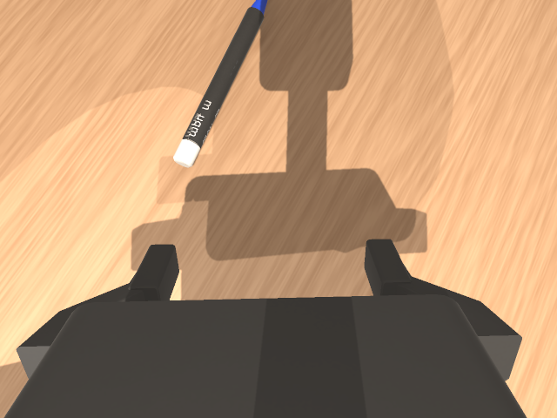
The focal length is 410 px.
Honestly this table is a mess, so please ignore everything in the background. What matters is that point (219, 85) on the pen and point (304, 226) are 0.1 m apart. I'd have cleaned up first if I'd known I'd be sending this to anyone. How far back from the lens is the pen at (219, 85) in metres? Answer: 0.249 m
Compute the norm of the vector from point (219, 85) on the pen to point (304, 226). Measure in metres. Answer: 0.1 m
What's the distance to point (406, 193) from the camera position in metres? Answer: 0.258 m
